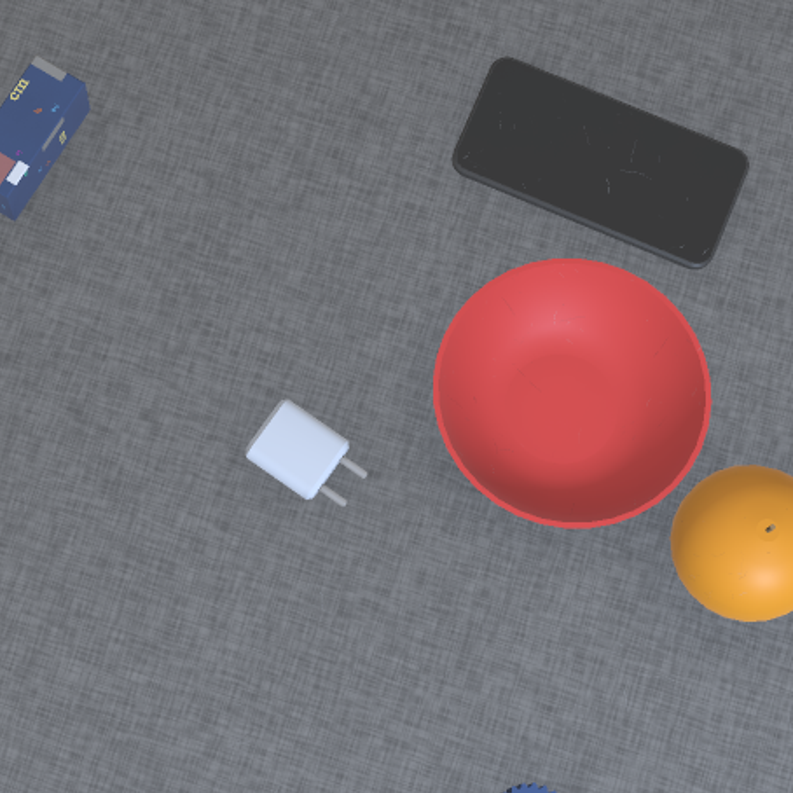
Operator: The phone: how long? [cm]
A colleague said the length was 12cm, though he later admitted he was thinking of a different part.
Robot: 15.3cm
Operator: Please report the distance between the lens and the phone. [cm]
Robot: 116.3cm
